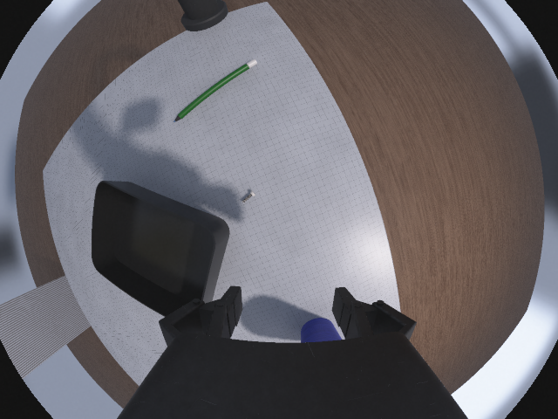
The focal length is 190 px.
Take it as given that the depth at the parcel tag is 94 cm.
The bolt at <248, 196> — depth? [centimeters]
Around 23.6 cm.
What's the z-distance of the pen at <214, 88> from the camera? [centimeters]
Around 22.1 cm.
